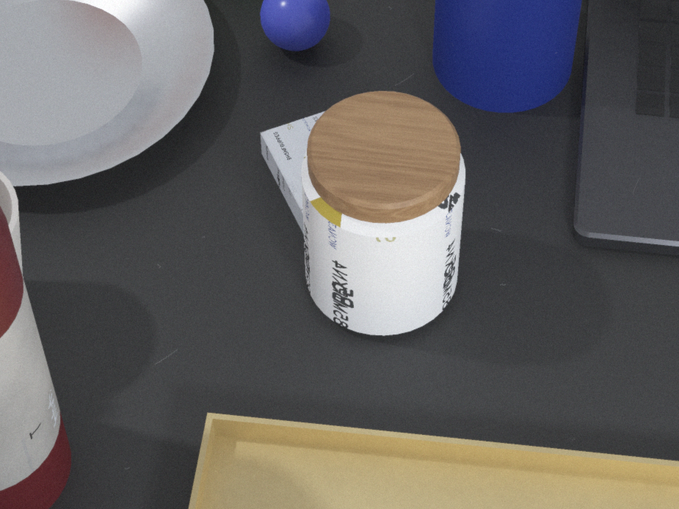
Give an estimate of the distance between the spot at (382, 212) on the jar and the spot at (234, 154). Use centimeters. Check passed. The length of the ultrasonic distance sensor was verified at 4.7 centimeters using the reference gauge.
It comes to 18.4 centimeters.
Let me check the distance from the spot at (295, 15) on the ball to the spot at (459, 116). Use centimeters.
Roughly 11.2 centimeters in a straight line.
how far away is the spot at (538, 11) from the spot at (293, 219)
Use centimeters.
About 17.6 centimeters apart.
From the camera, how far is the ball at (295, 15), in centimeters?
I'd estimate 98.4 centimeters.
